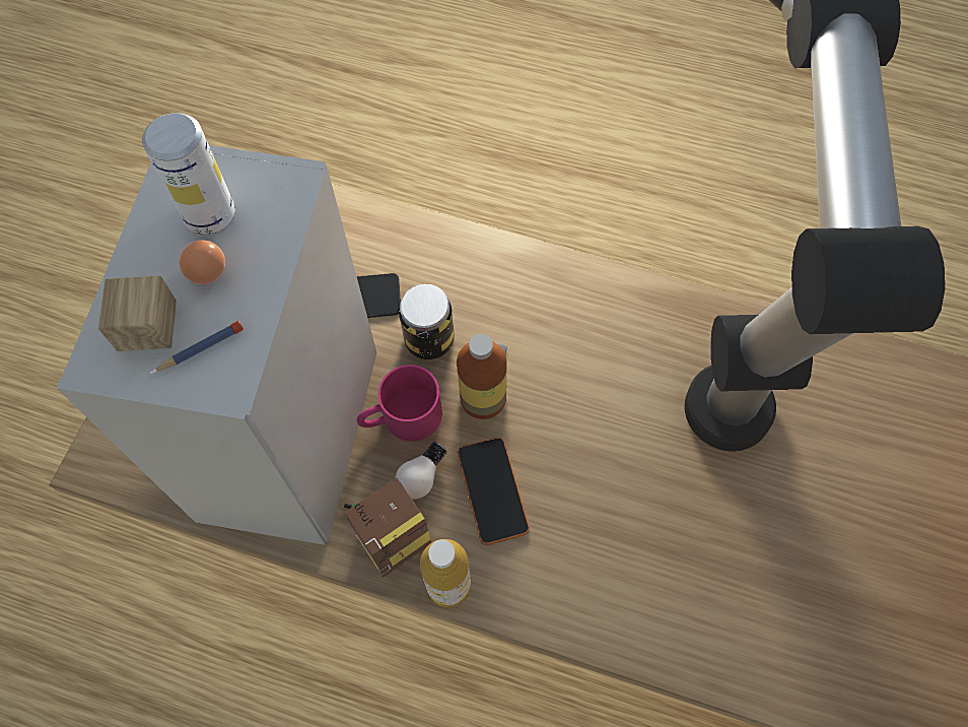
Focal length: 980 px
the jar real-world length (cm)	11.3
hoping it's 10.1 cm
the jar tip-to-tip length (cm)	11.3
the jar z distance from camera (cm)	134.3
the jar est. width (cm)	7
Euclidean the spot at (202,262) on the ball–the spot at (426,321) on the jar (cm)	45.8
